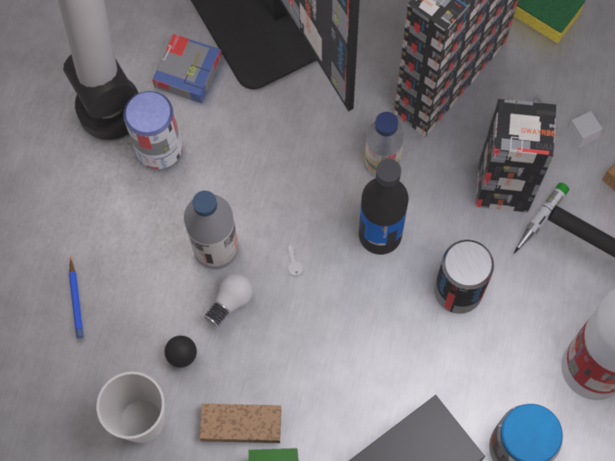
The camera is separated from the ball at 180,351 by 161 cm.
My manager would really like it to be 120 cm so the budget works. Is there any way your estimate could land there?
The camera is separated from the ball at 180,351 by 161 cm.
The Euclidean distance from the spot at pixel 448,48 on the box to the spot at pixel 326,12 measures 16 cm.
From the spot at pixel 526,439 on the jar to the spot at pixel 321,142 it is 52 cm.
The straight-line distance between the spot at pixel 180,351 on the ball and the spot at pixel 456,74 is 52 cm.
